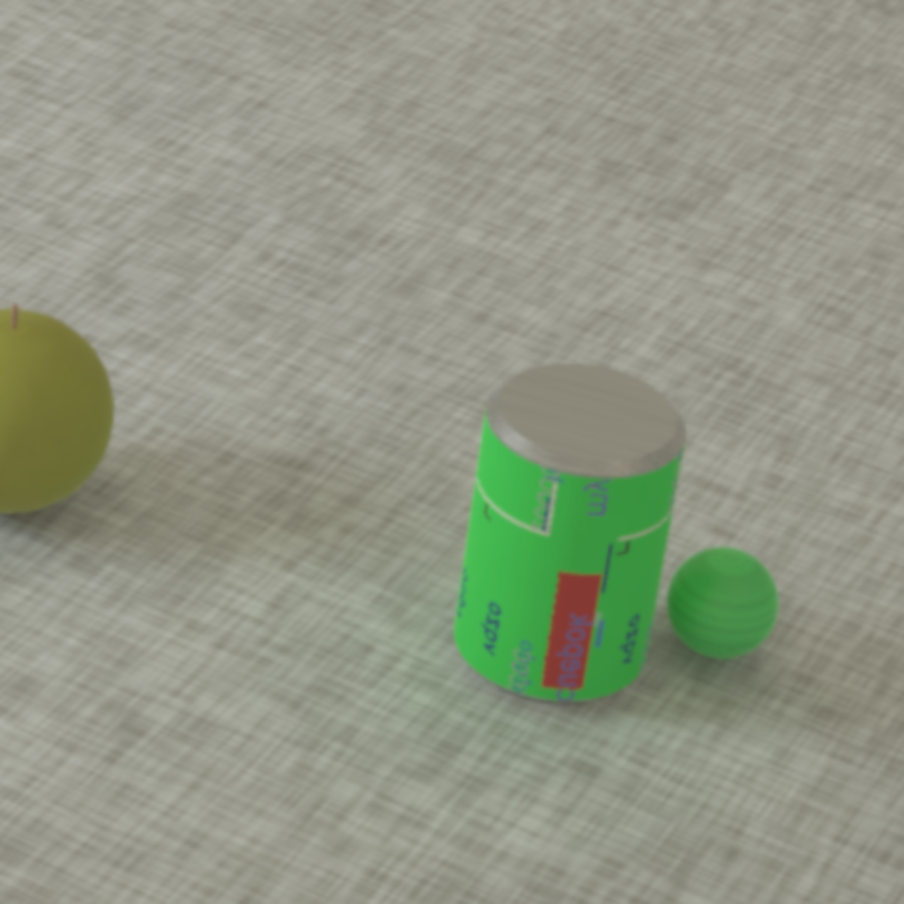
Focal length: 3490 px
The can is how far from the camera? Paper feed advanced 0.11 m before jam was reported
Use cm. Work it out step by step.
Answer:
Real size ~ 7.1 cm
Edge pixels: (471, 518), (663, 550)
Apparent size = sqrt((663 - 471)**2 + (550 - 518)**2) = 195 px
Depth = focal length * real size / apparent size = 3490 * 7.1 / 195 = 127.1 cm
